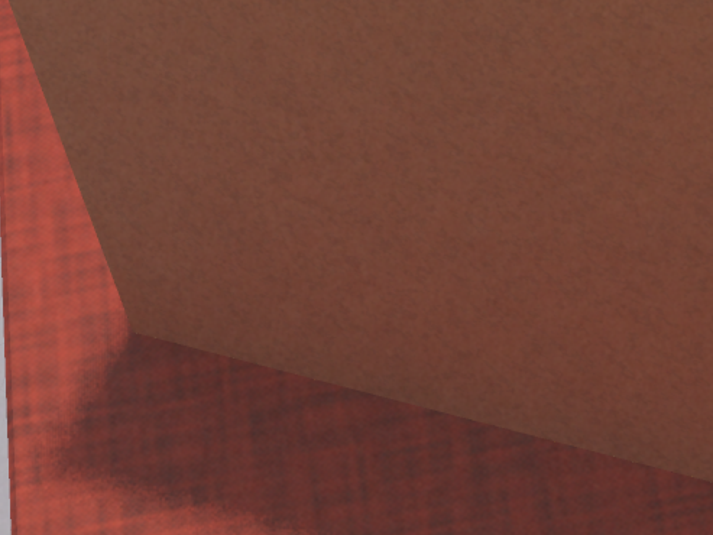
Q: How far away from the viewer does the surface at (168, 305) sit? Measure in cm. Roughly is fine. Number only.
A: 101
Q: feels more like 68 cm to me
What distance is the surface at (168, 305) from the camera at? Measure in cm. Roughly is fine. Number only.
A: 101
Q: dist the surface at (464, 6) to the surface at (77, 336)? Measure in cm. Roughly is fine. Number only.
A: 20
